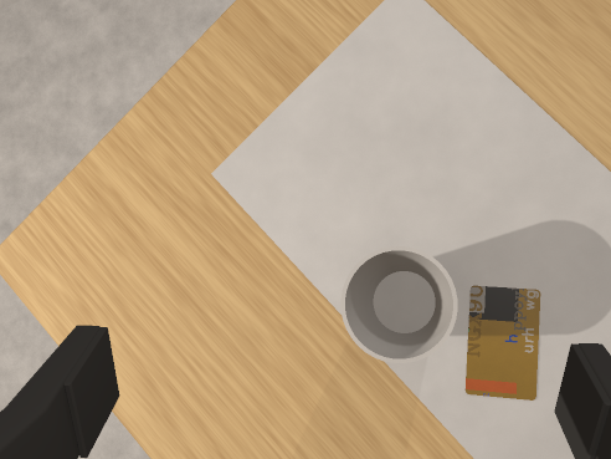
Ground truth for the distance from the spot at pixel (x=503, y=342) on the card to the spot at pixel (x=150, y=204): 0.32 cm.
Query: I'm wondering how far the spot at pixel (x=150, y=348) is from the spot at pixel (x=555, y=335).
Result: 0.34 meters.
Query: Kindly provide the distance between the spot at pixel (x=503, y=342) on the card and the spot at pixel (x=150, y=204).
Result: About 0.32 meters, going by the photo. Is 0.32 cm a typo?
